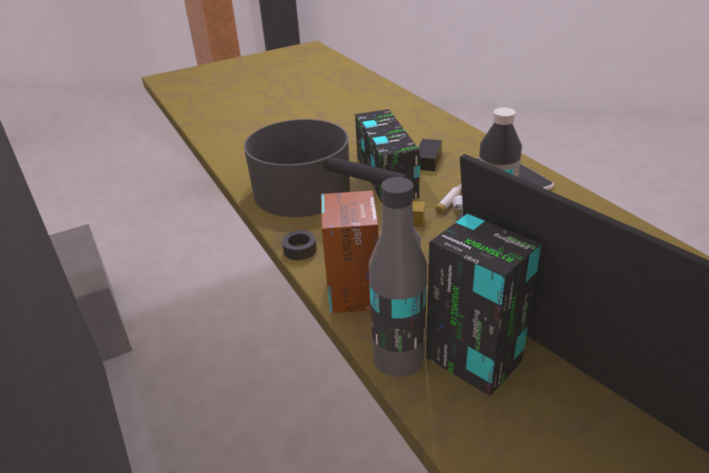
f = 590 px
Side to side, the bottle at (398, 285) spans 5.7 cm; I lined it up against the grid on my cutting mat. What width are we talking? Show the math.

Actual span = 5.7 cm (from the question)
No estimate is needed, so the answer is 5.7 cm.
